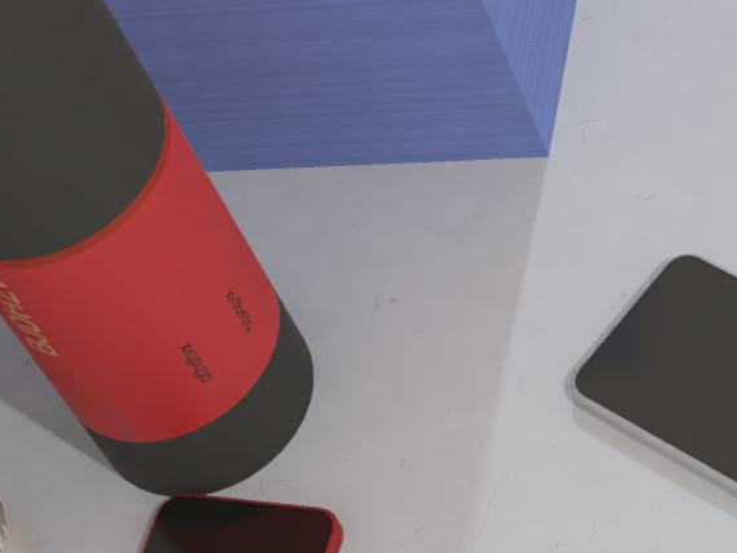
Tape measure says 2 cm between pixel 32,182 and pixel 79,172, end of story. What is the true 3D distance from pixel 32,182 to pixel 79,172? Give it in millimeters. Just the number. 20
